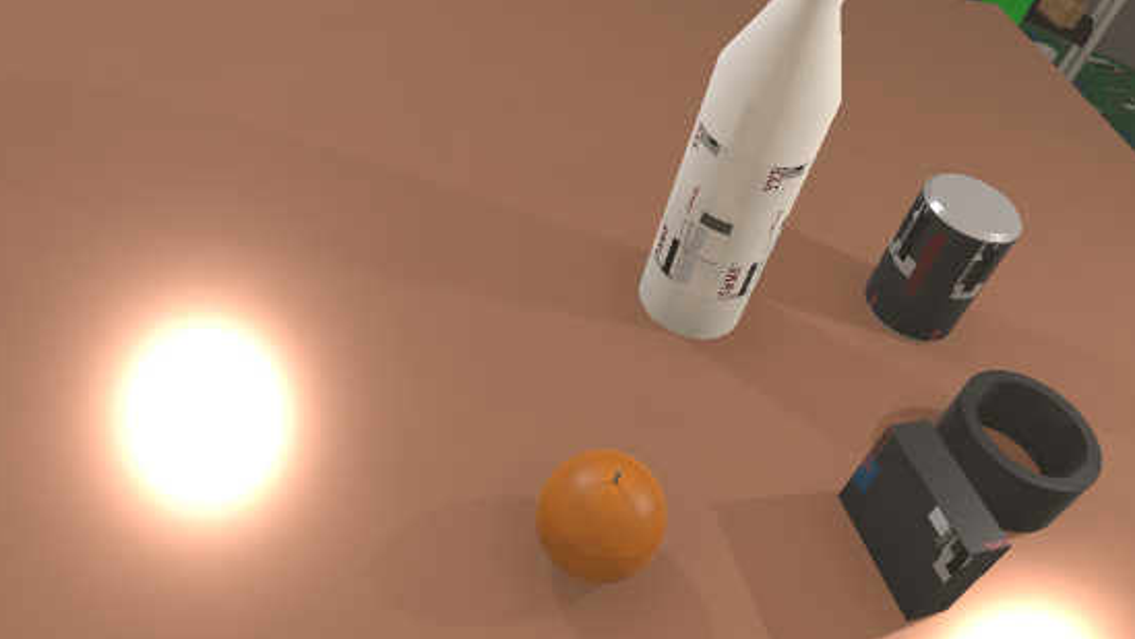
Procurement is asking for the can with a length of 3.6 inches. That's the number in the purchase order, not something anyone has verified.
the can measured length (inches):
4.9
